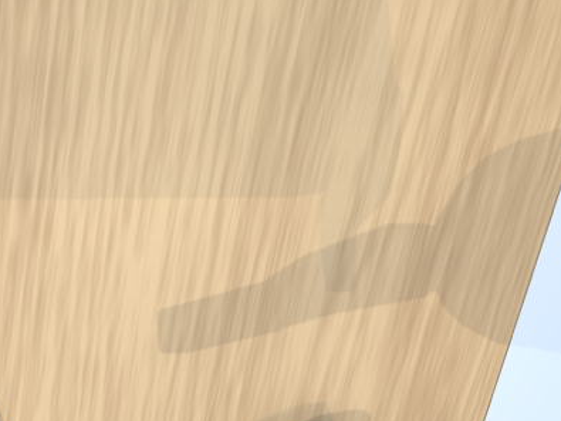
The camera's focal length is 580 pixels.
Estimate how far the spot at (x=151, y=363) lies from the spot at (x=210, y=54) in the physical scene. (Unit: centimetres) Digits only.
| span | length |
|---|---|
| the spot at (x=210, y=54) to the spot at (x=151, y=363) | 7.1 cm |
7.1
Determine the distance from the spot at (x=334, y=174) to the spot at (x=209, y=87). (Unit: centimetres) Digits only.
3.3
